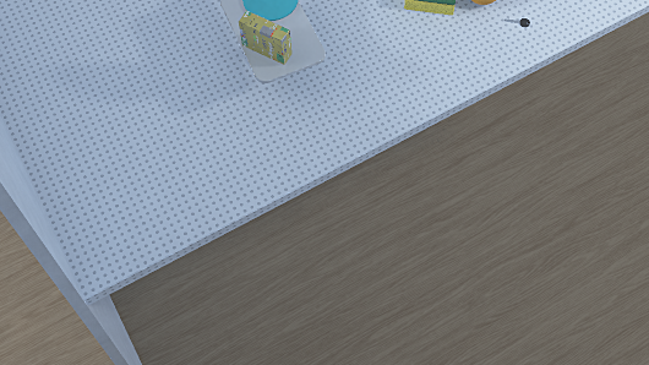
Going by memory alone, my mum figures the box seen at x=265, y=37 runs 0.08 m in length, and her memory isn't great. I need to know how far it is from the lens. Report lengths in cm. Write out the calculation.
True size ≈ 9.8 cm
Endpoints: (239, 25), (290, 49)
Size in the image = √((290 − 239)² + (49 − 25)²) = 56 px
Focal length ≈ 970 px
Distance = focal length × true size / size in the image = 970 × 9.8 / 56 = 169.8 cm
